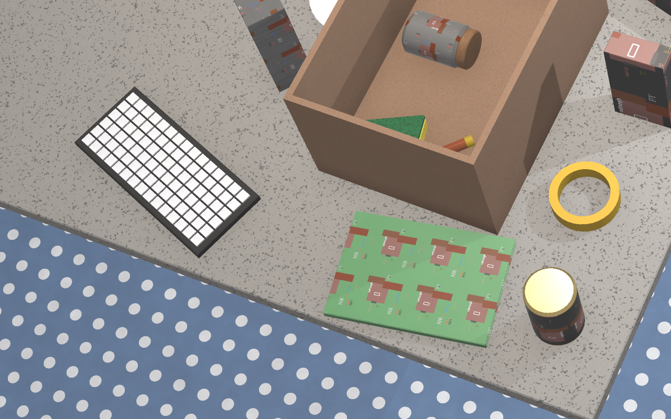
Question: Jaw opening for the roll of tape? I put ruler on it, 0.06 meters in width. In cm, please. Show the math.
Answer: True span = 6.0 cm (your figure)
Answer: 6.0 cm
